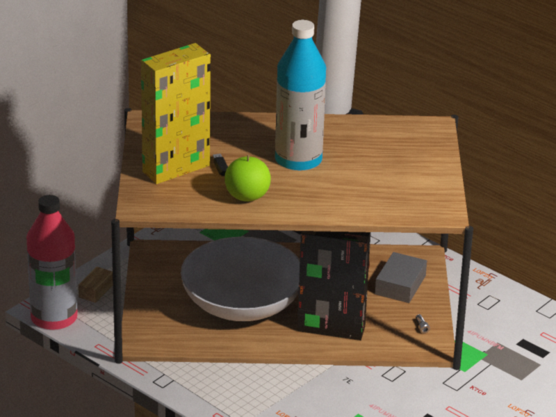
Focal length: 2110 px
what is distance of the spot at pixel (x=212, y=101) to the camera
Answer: 539 cm
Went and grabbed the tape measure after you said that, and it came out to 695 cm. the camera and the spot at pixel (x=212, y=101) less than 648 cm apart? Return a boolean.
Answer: False
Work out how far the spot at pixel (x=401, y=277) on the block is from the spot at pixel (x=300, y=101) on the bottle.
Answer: 46 cm
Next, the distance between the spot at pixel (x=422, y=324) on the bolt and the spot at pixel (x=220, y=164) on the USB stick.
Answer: 49 cm
